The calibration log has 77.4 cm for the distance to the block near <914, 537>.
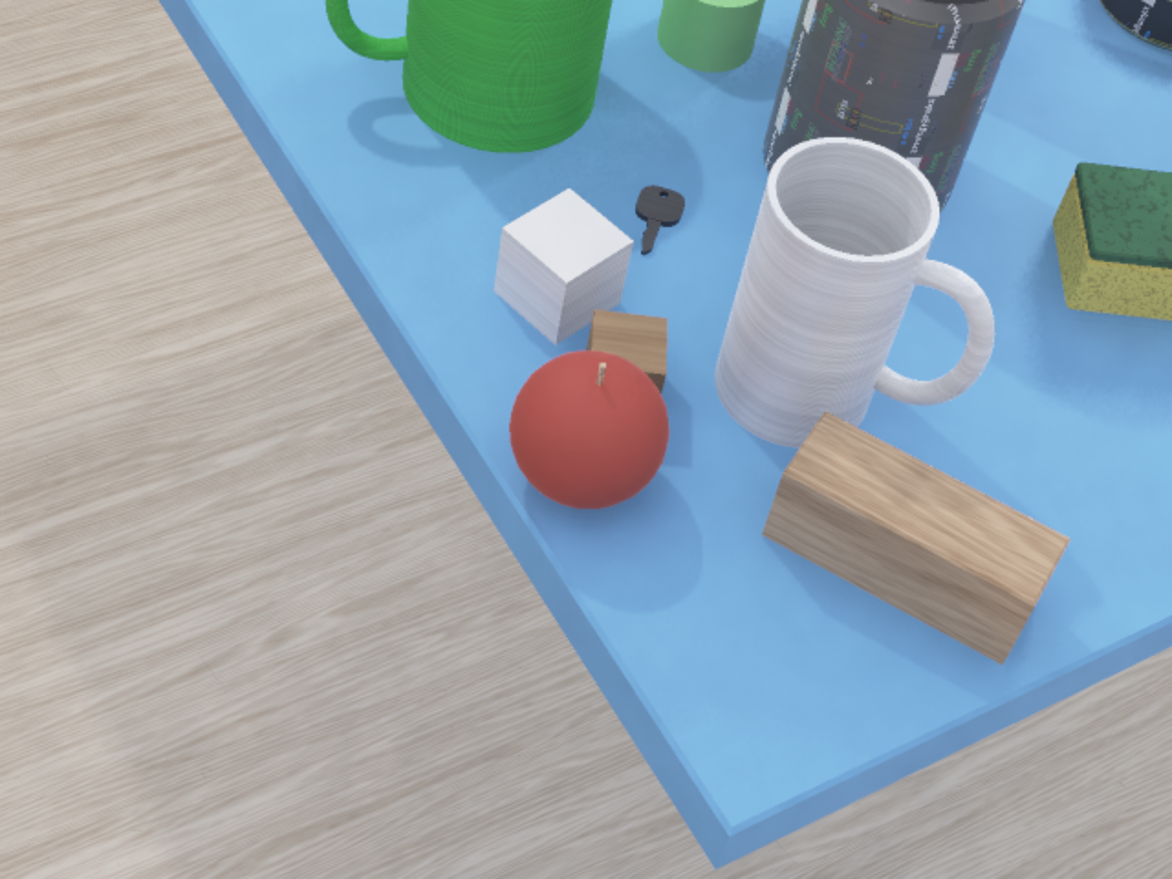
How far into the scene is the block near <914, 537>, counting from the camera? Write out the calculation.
Depth ≈ 77.4 cm (your figure)
So the depth is 77.4 cm.
